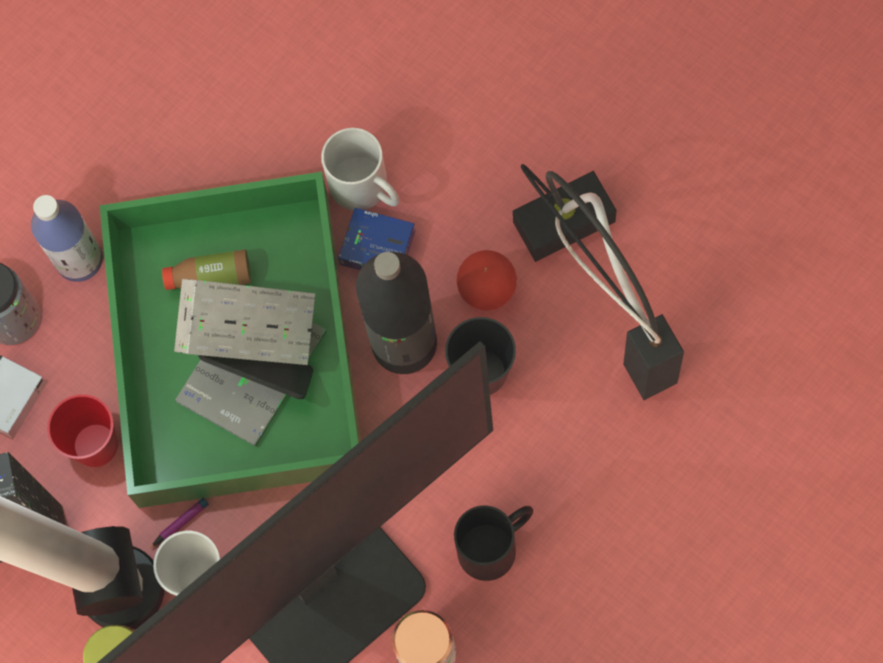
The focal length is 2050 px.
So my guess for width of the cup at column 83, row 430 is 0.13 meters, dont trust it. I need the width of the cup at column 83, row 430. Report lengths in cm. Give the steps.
Depth ≈ 264.1 cm
Edges: (51, 413), (118, 443)
Apparent size = sqrt((118 - 51)^2 + (443 - 413)^2) = 73 px
Physical size = depth * apparent size / focal length = 264.1 * 73 / 2050 = 9.4 cm
